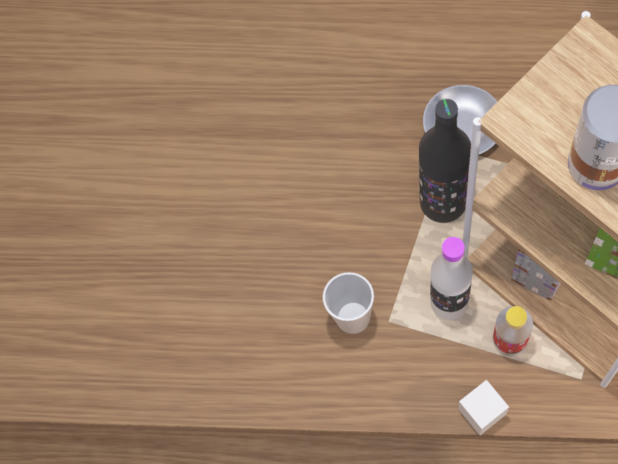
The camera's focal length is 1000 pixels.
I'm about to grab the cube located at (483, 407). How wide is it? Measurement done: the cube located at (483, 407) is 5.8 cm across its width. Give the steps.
Actual size: about 5.8 cm (given)
Answer: 5.8 cm
